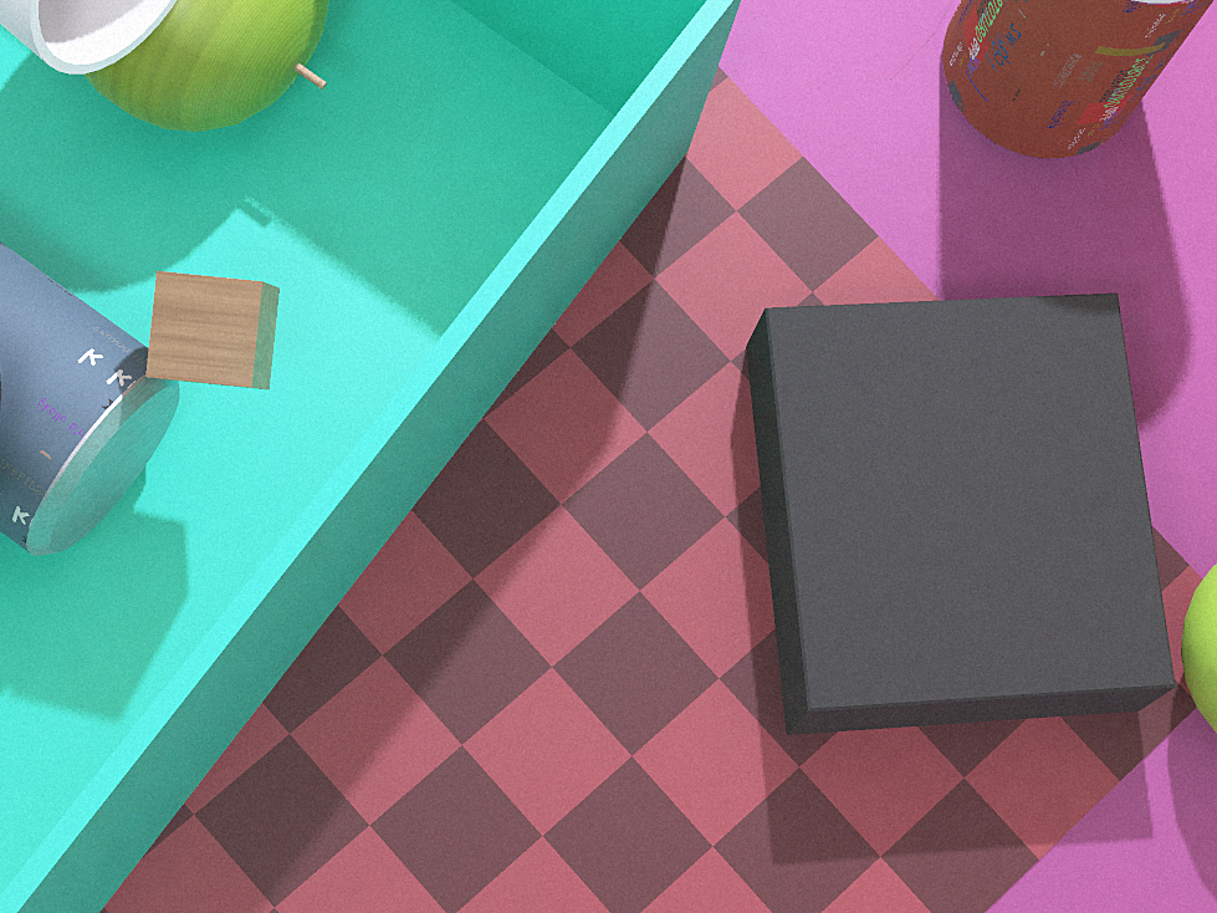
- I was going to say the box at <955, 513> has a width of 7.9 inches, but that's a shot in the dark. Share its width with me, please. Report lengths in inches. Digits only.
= 4.5
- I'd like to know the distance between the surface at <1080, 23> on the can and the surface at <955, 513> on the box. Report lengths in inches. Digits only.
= 5.8
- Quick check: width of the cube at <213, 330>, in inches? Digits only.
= 1.3
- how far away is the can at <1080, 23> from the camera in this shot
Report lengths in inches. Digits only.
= 30.6
